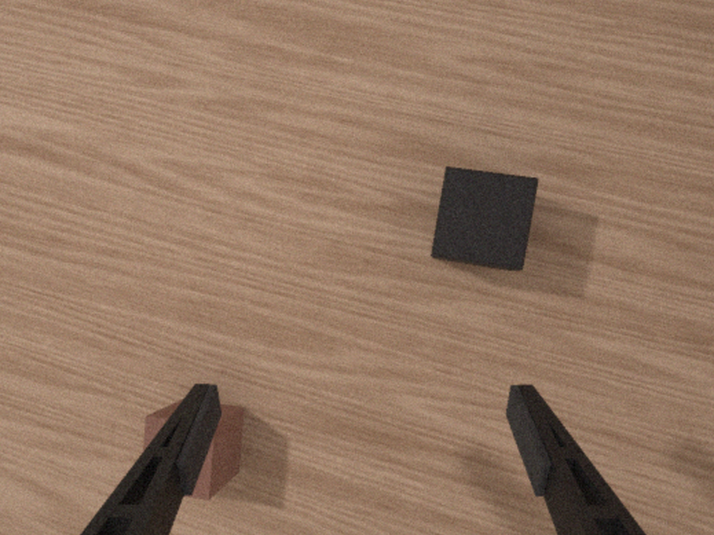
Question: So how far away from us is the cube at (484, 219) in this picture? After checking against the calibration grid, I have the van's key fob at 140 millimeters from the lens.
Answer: 184 millimeters

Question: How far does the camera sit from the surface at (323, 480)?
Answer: 226 millimeters

